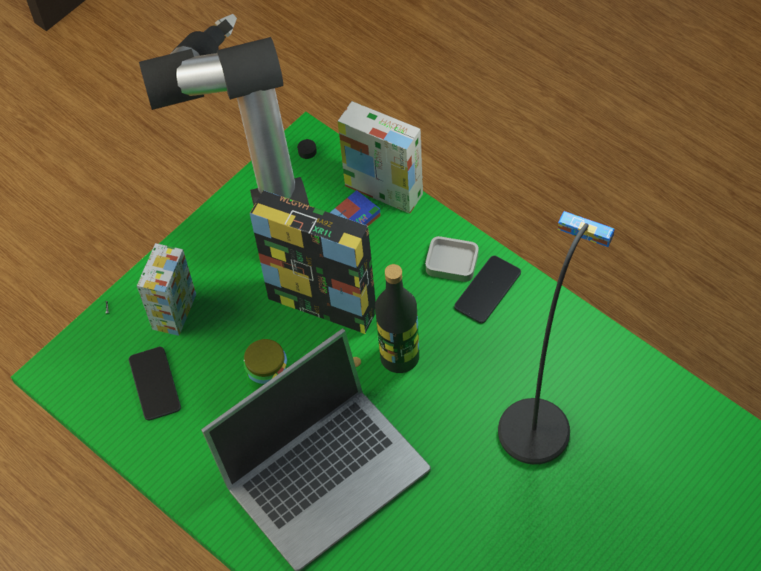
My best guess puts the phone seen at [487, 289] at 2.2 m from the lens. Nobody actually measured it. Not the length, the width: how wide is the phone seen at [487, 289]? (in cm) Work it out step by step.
Depth ~ 289.9 cm
Endpoints: (474, 279), (501, 299)
Apparent span = sqrt((501 - 474)**2 + (299 - 279)**2) = 34 px
Focal length ~ 1480 px
Real span = depth * apparent span / focal length = 289.9 * 34 / 1480 = 6.7 cm
